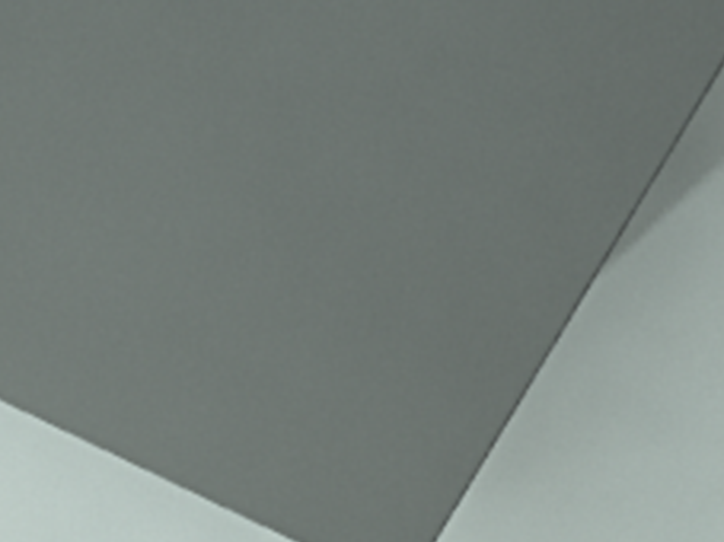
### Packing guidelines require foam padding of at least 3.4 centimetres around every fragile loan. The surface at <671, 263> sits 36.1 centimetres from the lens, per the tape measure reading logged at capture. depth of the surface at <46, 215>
around 27.9 centimetres

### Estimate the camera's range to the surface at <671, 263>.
36.1 centimetres

